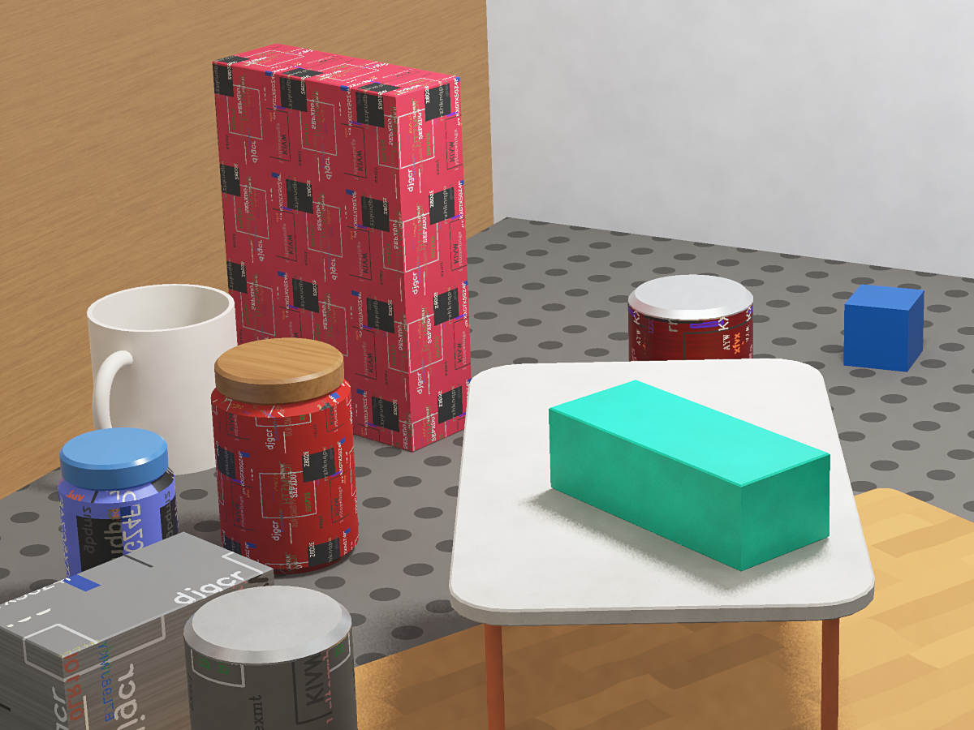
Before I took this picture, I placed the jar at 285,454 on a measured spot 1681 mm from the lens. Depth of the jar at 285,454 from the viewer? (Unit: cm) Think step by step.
Distance = 168.1 cm (given)
Answer: 168.1 cm
